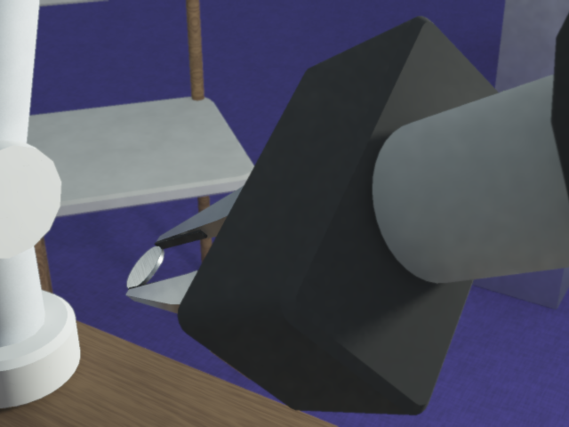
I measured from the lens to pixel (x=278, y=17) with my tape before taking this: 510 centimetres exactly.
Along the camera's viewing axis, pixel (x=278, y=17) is 510 centimetres out.
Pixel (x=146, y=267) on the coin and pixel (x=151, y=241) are 238 centimetres apart.
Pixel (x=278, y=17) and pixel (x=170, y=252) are 266 centimetres apart.
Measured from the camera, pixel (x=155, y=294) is 46 centimetres away.
